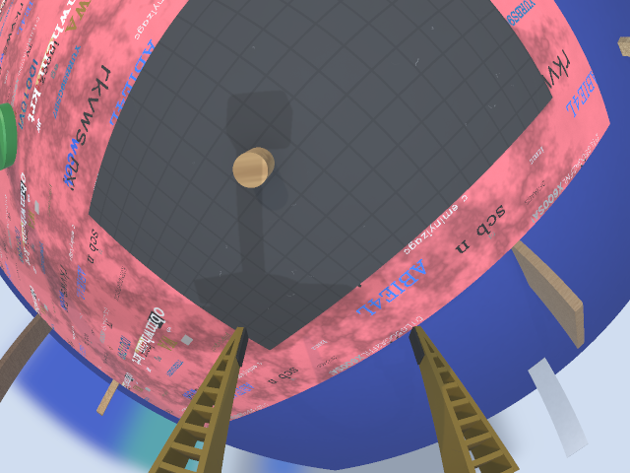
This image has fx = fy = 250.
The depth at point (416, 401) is 2.02 m.
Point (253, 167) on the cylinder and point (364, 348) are 0.21 m apart.
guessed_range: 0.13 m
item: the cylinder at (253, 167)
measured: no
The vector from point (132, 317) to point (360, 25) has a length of 0.37 m.
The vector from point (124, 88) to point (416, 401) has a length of 2.84 m.
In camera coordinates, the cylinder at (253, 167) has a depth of 0.14 m.
